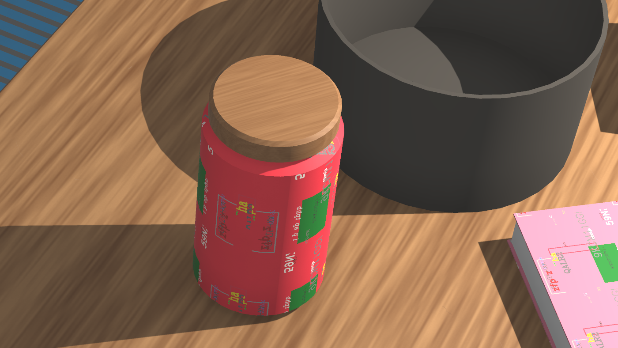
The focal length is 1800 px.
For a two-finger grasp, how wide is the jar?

7.2cm

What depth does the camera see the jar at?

90.9cm

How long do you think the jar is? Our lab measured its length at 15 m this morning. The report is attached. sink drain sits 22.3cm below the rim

About 14.6cm, going by the photo. Is 15 m a typo?

